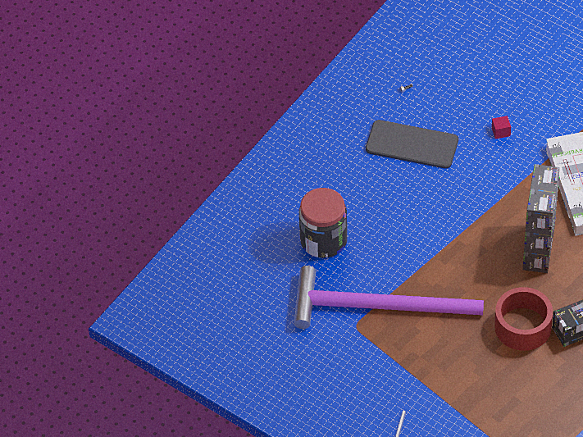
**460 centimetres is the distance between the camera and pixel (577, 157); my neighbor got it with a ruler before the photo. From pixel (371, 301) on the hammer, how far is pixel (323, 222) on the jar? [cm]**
Approximately 16 centimetres.

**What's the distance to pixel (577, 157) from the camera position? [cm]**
460 centimetres.

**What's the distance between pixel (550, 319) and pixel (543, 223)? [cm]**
Approximately 17 centimetres.

